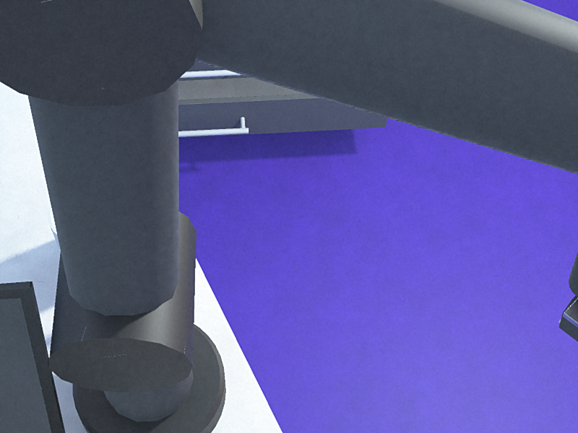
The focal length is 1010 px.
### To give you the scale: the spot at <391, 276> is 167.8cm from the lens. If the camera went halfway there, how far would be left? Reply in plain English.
It works out to 83.9cm.

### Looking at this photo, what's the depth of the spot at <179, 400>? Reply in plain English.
70.6cm.

